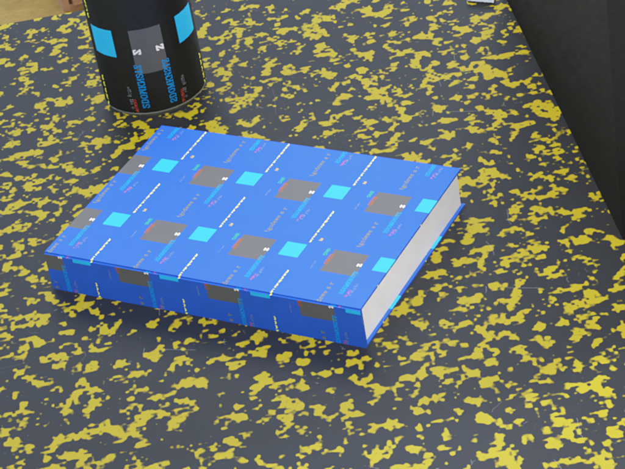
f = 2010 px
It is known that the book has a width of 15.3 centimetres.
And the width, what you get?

15.3 centimetres

